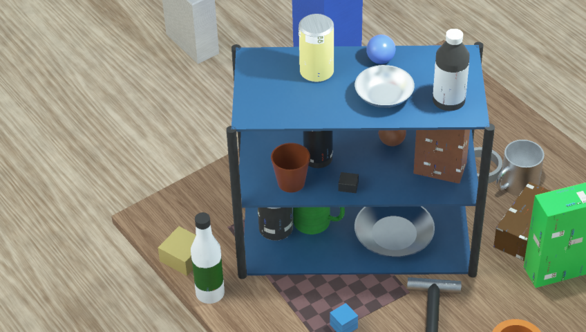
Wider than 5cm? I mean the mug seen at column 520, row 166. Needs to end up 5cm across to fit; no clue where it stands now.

yes

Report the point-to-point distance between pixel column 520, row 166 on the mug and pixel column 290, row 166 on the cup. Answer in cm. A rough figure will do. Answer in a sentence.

Pixel column 520, row 166 on the mug and pixel column 290, row 166 on the cup are 53cm apart.

